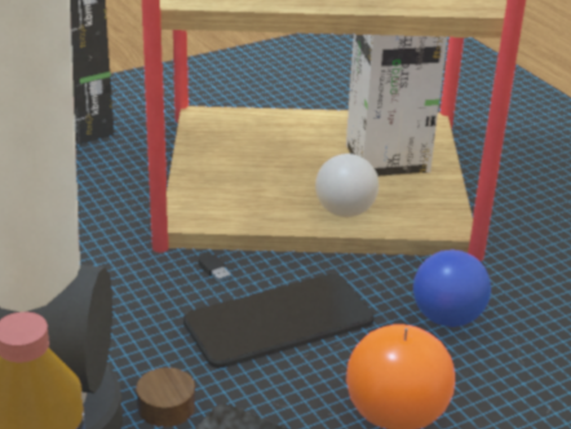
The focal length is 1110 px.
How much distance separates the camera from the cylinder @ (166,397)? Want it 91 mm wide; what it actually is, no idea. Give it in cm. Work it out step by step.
Real span ≈ 4.2 cm
Edges: (137, 397), (194, 397)
Span in the image = 194 − 137 = 57 px
Distance = focal length × real span / span in the image = 1110 × 4.2 / 57 = 81.8 cm
